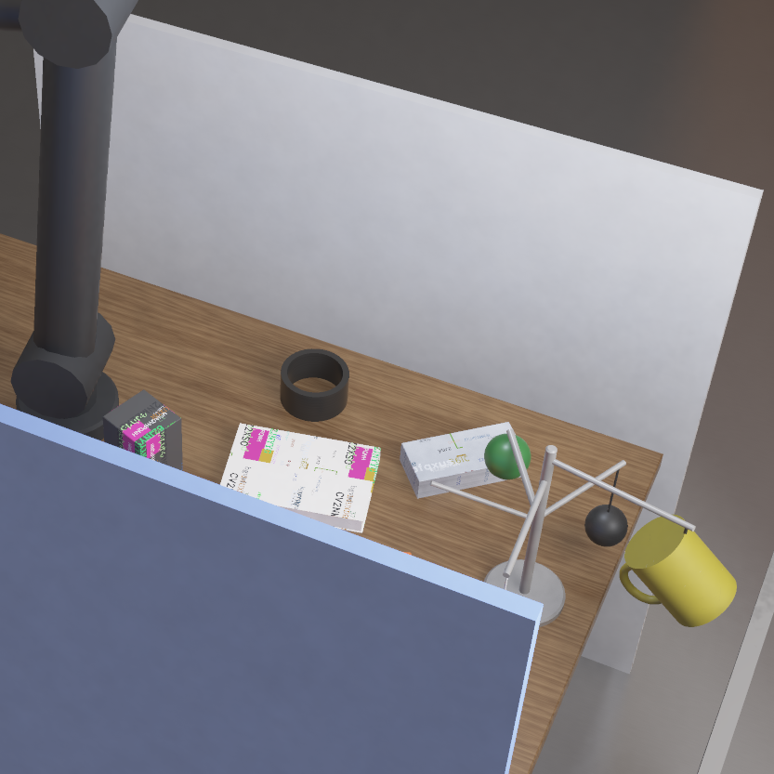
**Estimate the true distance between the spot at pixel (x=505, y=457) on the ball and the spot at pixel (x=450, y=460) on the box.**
approx 0.18 m

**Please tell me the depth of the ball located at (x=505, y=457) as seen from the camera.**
It's 2.12 m away.

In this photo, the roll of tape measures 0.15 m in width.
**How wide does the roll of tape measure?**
Using the given value, 0.15 m.

